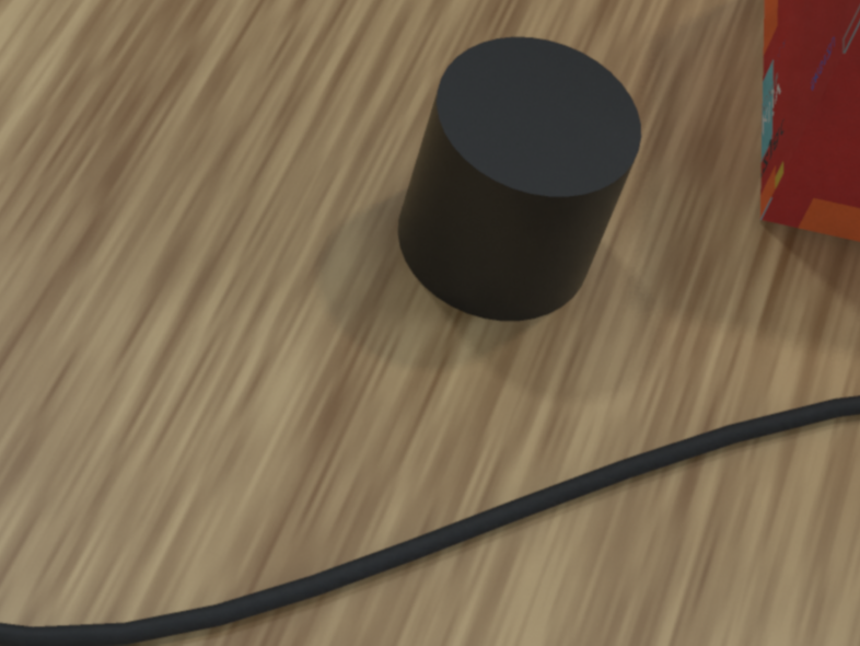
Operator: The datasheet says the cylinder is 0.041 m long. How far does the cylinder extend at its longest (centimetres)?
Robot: 4.1cm
